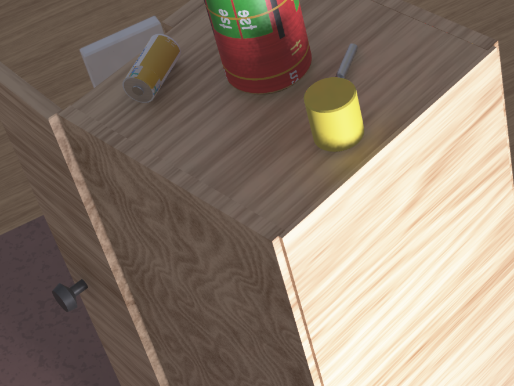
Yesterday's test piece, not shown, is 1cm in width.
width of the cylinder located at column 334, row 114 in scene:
4cm
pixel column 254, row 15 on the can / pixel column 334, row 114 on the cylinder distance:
9cm
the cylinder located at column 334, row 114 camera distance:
95cm
